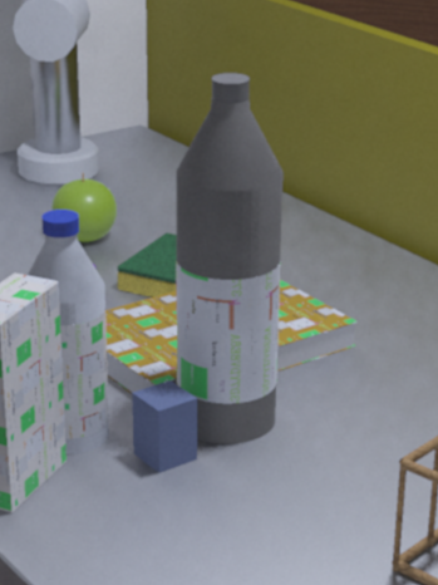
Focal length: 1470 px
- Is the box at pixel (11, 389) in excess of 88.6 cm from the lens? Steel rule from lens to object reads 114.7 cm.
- Yes.
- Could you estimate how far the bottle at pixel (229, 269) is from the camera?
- ~122 cm.
